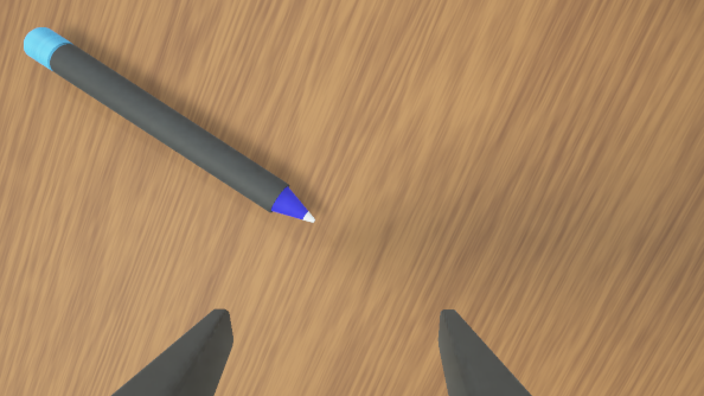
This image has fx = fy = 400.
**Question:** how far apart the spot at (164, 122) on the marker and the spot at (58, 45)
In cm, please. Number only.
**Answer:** 4.9

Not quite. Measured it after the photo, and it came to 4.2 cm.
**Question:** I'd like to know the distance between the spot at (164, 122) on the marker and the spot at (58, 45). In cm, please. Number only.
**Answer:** 4.2

